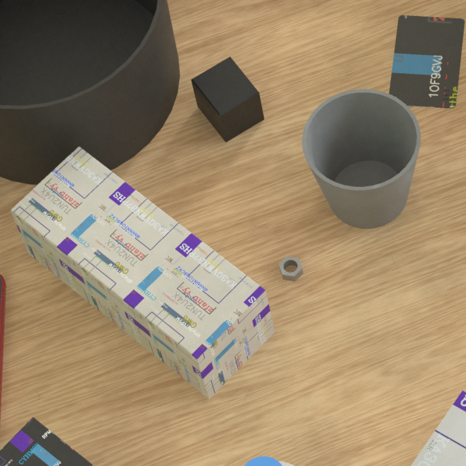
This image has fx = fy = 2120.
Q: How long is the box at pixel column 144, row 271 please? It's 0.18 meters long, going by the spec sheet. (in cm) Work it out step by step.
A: True size ≈ 18.0 cm (given)
No estimate is needed, so the answer is 18.0 cm.
